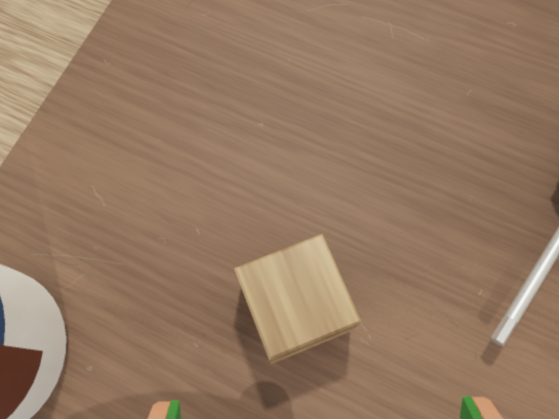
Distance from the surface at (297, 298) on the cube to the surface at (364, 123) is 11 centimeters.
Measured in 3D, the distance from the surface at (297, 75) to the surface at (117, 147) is 10 centimeters.
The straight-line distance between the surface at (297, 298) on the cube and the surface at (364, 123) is 11 centimeters.
